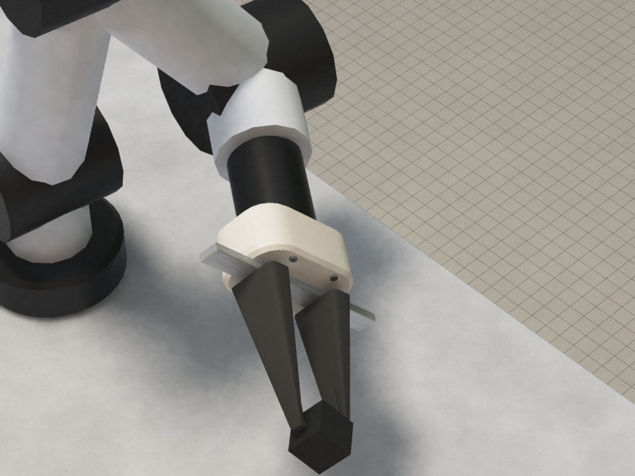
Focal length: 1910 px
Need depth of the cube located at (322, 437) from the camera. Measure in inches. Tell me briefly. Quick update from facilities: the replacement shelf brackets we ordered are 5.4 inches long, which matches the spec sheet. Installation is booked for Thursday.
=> 40.6 inches.
